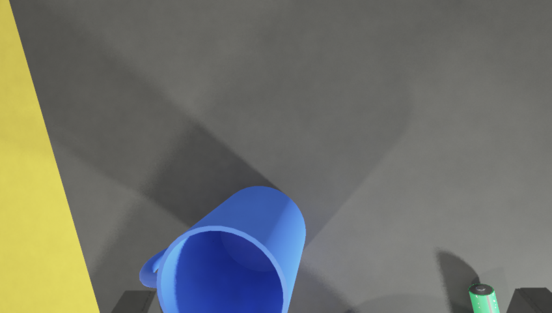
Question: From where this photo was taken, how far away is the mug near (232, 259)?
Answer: 0.309 m.

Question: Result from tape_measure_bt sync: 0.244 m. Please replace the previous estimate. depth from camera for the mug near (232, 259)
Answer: 0.244 m.

